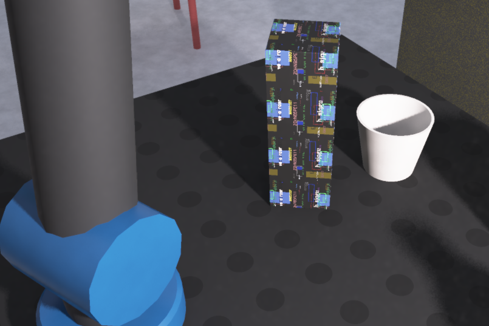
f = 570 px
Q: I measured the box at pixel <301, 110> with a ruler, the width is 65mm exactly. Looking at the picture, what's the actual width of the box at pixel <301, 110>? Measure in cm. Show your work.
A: Physical span ≈ 6.5 cm (as stated)
Answer: 6.5 cm
